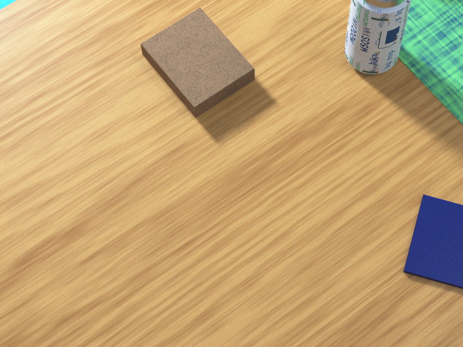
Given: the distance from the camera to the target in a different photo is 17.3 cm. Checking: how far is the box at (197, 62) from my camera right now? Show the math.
Real size ~ 11.5 cm
Endpoints: (168, 26), (228, 97)
Size in the image = sqrt((228 - 168)**2 + (97 - 26)**2) = 93 px
Focal length ~ 1000 px
Depth = focal length * real size / size in the image = 1000 * 11.5 / 93 = 123.7 cm
